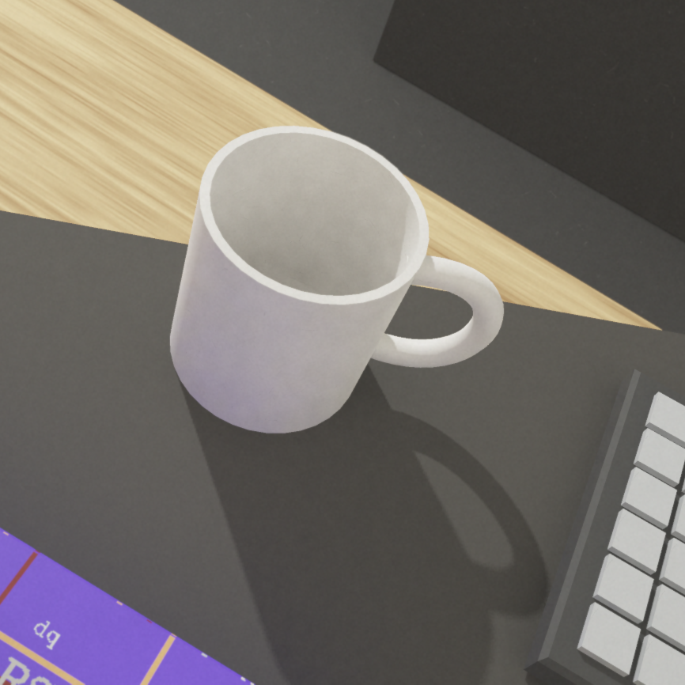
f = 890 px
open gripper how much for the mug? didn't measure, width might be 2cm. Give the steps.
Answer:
Distance from the camera ≈ 28.9 cm
Edges: (171, 327), (425, 215)
Size in the image = √((425 − 171)² + (327 − 215)²) = 278 px
Actual size = distance from the camera × size in the image ÷ focal length = 28.9 × 278 ÷ 890 = 9.0 cm
